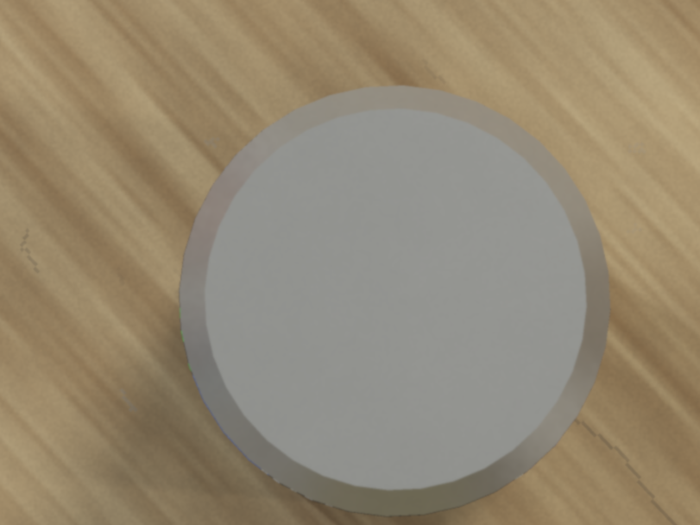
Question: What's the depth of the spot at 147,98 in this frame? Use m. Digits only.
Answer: 0.63

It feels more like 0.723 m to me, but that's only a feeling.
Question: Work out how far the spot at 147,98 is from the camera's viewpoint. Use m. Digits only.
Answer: 0.63

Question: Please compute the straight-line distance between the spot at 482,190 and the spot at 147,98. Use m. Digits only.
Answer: 0.137

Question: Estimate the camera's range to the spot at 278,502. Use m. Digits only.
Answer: 0.626

